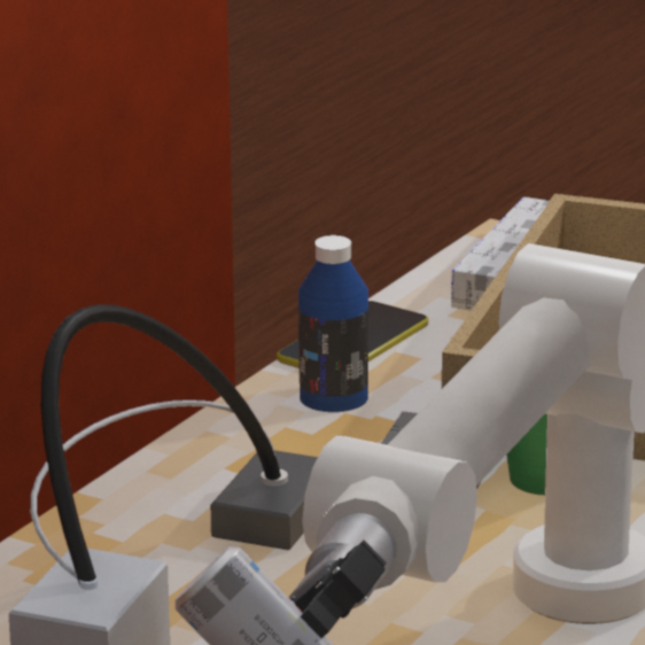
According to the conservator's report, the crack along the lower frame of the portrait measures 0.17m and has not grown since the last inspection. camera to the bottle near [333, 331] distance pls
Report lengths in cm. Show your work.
Actual size: about 15.1 cm
Edges: (333, 236), (333, 411)
Size in the image = 411 - 236 = 175 px
Focal length: about 2970 px
Depth = focal length * actual size / size in the image = 2970 * 15.1 / 175 = 256.3 cm
